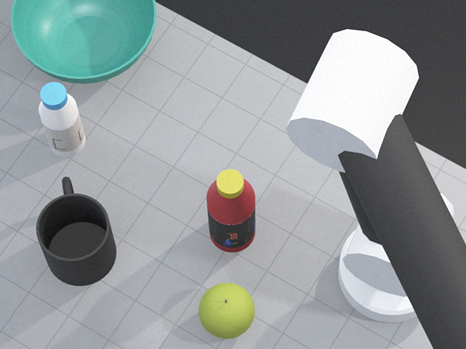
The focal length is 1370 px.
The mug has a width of 0.08 m.
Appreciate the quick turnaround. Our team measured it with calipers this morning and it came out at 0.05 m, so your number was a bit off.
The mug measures 0.05 m across.
